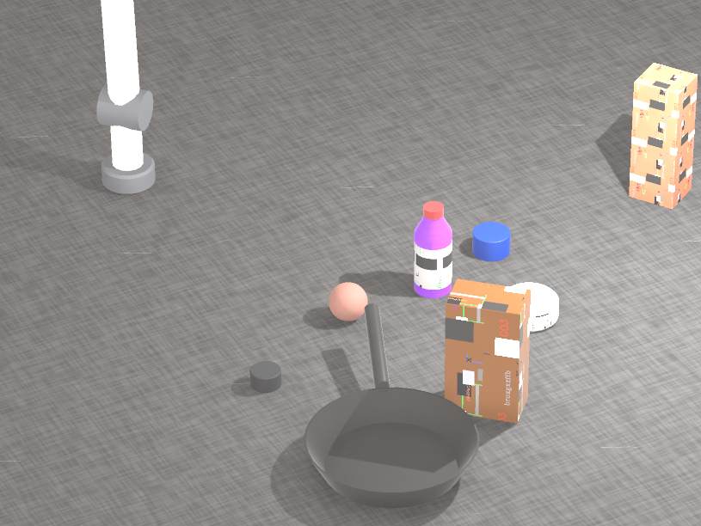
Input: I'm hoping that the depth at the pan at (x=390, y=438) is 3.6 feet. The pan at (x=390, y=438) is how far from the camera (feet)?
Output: 15.5 feet.
